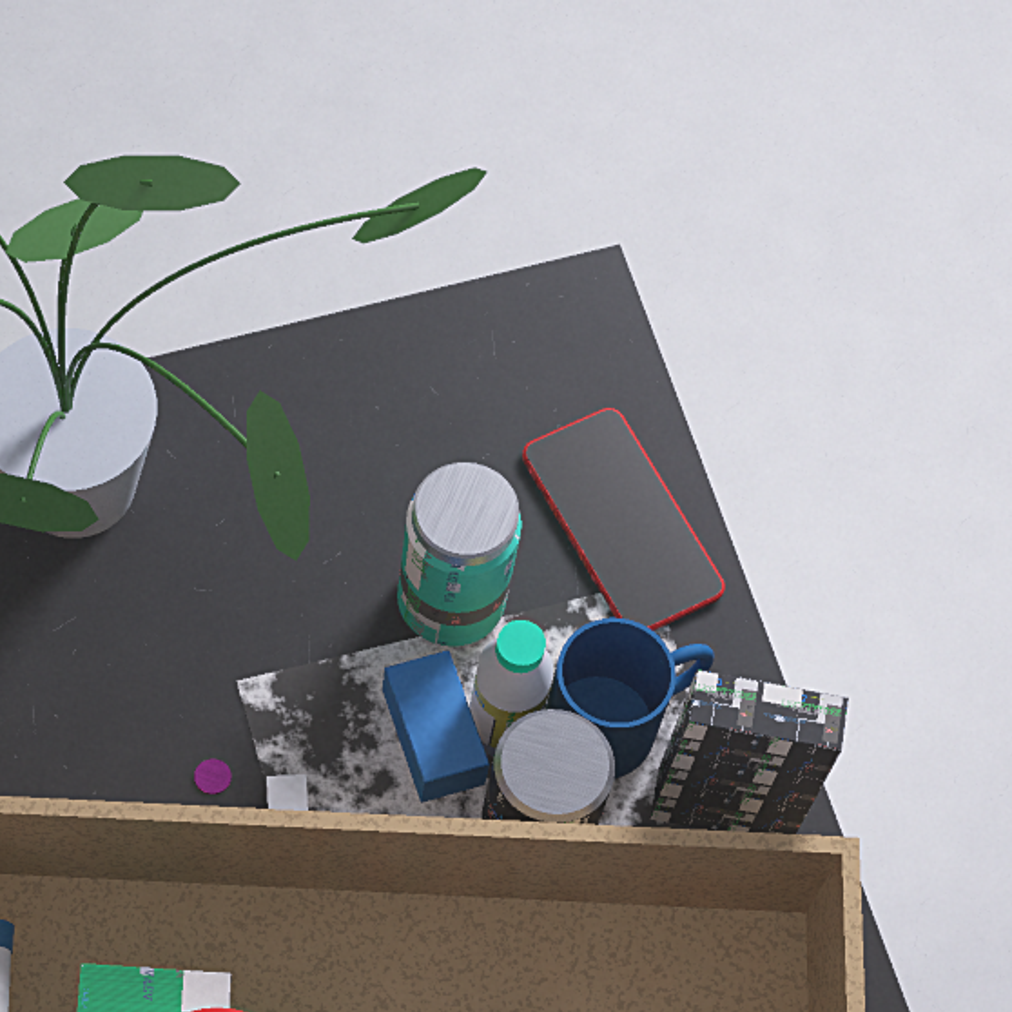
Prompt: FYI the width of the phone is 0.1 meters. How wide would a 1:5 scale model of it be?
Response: 0.02 meters.

